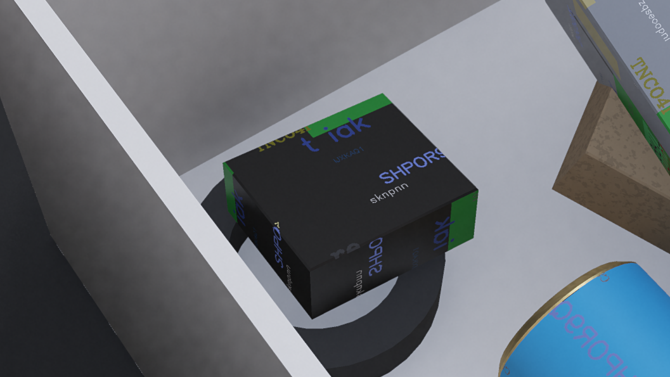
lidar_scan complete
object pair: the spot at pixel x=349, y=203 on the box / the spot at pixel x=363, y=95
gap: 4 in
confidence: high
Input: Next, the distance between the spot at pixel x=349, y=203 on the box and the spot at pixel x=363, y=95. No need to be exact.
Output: 4 in
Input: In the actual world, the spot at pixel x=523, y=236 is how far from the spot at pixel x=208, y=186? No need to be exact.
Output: 5 in
